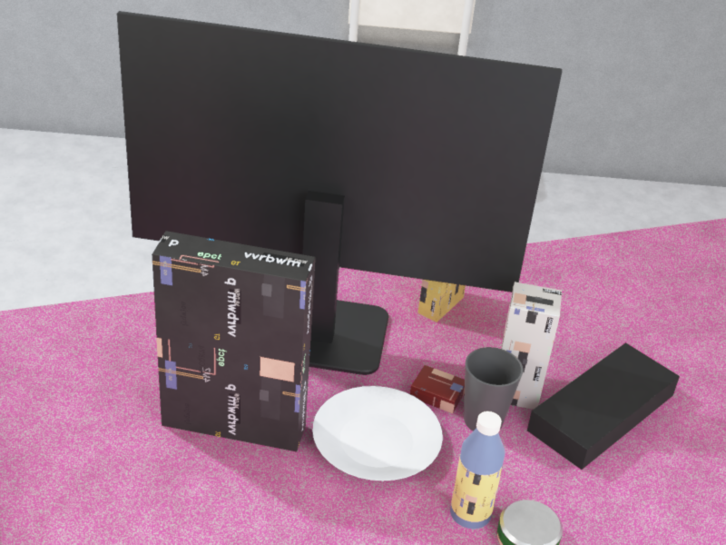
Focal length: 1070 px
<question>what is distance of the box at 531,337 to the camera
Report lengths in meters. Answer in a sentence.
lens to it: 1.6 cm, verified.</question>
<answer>Roughly 1.57 m. The 1.6 cm figure must have the wrong number or unit.</answer>
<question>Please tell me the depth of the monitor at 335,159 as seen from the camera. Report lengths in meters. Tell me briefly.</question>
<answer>Looks like 1.55 m.</answer>
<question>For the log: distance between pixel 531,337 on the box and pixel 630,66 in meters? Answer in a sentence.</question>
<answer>My estimate is 2.45 m.</answer>
